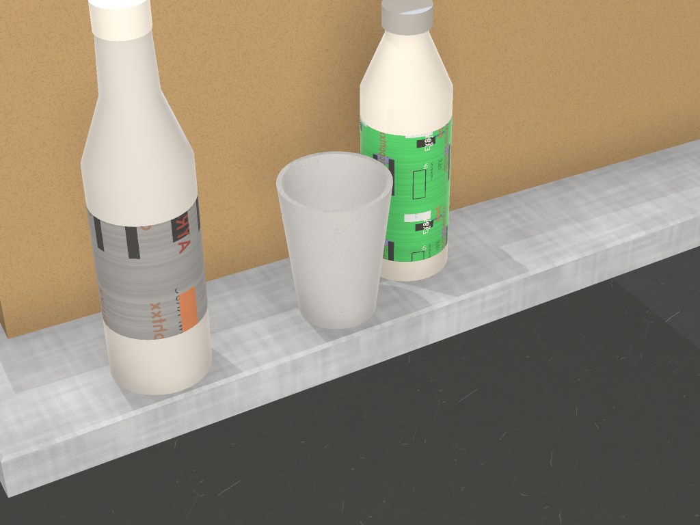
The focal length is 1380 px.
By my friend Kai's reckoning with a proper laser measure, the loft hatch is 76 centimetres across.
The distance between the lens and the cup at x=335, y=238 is 78.7 centimetres.
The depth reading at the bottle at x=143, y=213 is 71.6 centimetres.
